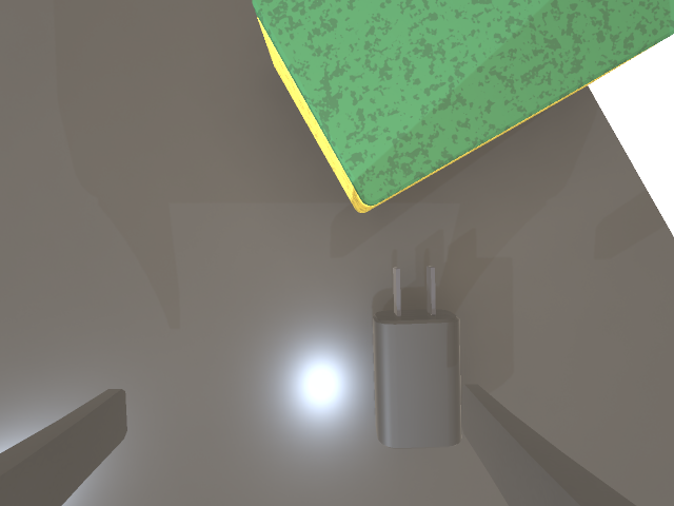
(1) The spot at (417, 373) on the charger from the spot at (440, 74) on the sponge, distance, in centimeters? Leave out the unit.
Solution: 9.6
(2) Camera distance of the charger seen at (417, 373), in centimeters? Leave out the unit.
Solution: 12.4
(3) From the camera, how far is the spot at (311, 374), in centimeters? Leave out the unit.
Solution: 14.4
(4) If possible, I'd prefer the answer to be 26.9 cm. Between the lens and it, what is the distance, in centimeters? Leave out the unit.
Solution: 14.4
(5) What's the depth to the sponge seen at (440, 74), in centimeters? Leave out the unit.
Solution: 10.2
